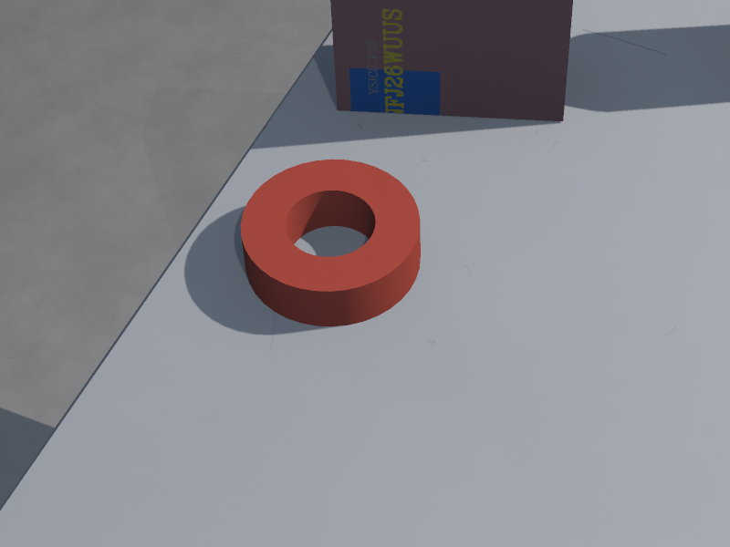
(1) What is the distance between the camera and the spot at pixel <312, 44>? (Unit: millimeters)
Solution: About 2027 millimetres
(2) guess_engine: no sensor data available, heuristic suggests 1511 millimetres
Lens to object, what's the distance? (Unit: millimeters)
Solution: About 2027 millimetres
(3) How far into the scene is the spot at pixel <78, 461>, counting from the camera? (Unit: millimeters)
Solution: About 534 millimetres
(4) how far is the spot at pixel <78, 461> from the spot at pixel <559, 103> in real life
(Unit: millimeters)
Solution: About 229 millimetres
